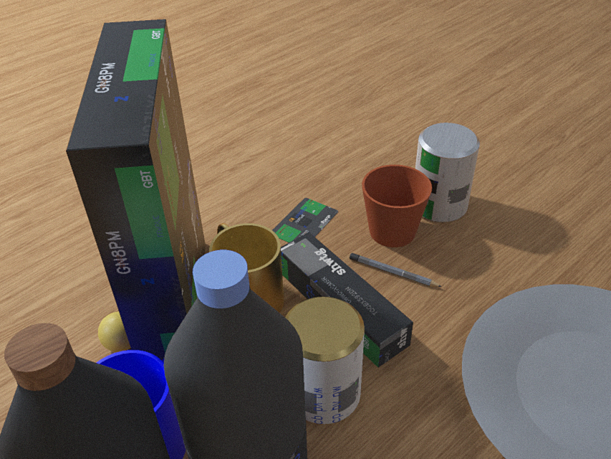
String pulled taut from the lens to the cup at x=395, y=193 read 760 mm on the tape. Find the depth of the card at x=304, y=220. 778 mm
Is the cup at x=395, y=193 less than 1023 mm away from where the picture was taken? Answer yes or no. yes
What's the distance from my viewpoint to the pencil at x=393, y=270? 706 mm
